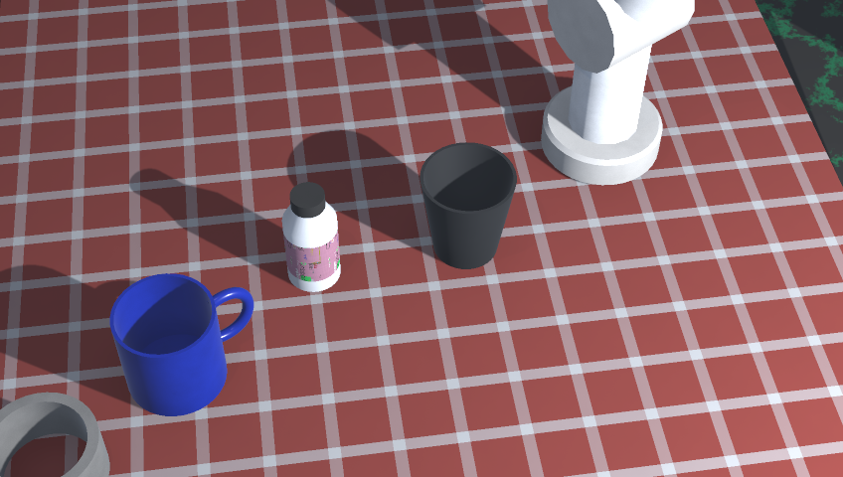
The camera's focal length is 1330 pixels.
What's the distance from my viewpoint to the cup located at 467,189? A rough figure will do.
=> 48 inches.
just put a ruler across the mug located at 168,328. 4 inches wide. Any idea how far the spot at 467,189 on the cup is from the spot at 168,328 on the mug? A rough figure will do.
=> 13 inches.
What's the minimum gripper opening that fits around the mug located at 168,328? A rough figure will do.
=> 4 inches.
